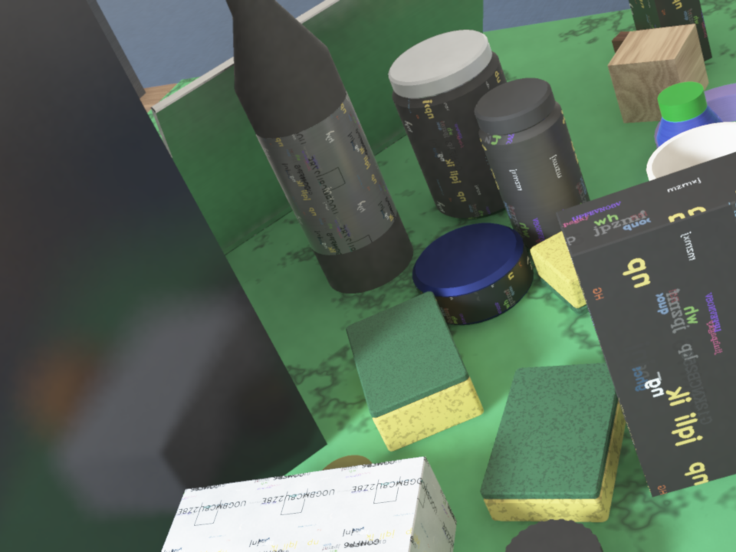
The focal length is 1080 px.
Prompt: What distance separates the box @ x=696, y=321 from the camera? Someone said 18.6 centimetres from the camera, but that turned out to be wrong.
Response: 53.3 centimetres

